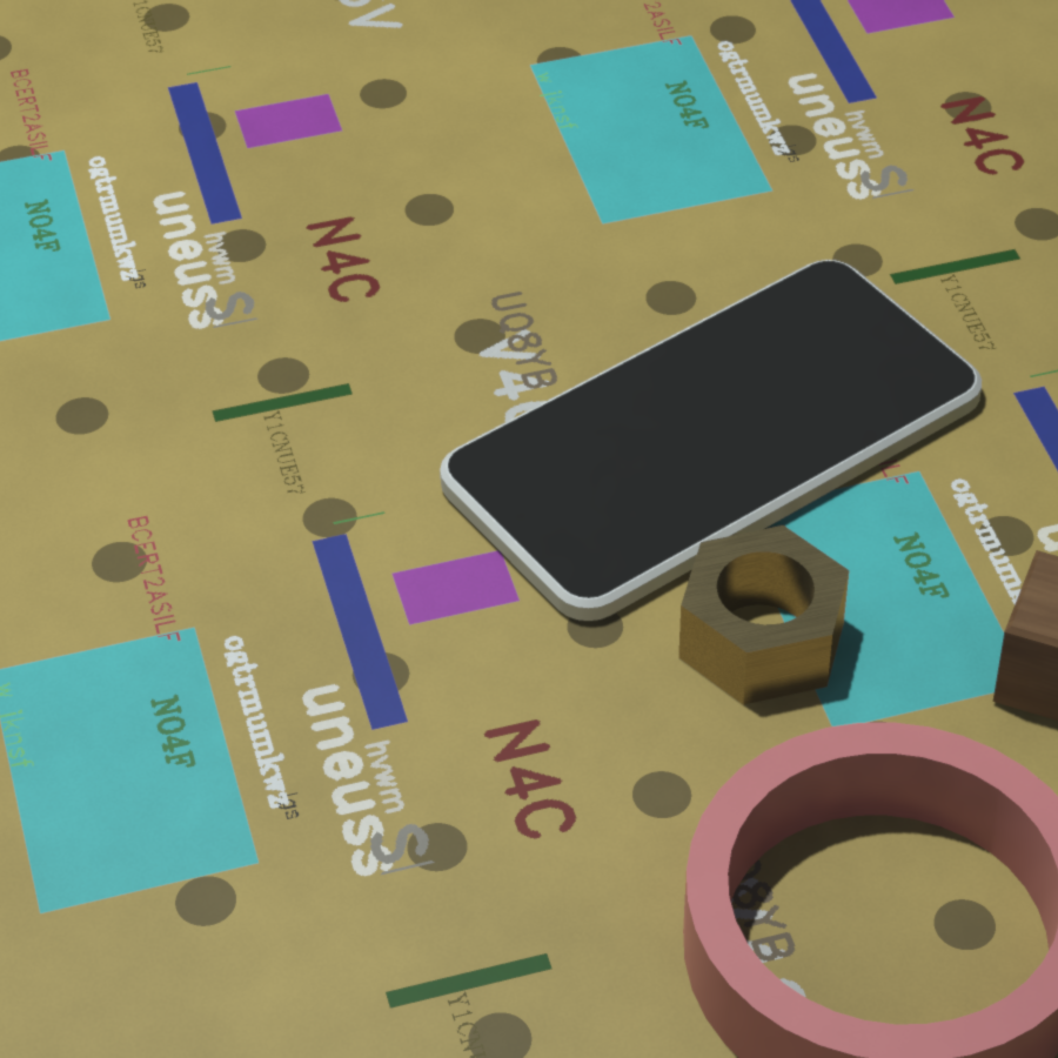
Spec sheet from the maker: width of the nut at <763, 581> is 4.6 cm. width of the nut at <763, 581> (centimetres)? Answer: 4.6 cm.
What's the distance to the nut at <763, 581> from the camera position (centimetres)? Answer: 86.3 cm.
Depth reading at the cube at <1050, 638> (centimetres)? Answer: 81.7 cm.
